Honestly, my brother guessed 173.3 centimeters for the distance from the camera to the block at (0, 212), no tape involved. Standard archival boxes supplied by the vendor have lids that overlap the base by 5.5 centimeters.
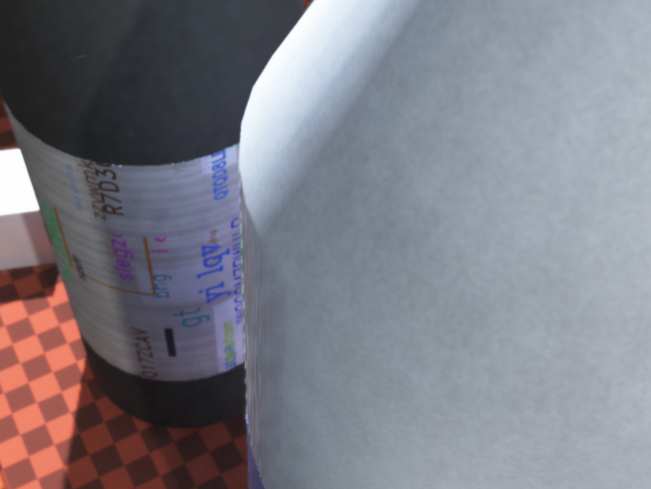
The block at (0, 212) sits 35.7 centimeters from the camera.
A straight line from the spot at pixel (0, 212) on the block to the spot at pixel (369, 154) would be 30.1 centimeters long.
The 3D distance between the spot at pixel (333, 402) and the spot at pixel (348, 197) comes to 3.1 centimeters.
